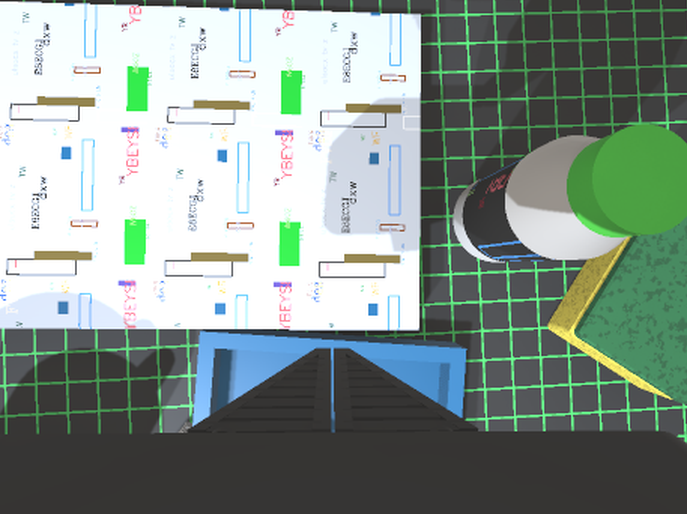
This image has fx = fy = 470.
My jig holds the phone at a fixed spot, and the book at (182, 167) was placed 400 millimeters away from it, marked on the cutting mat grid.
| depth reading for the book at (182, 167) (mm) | 400 |
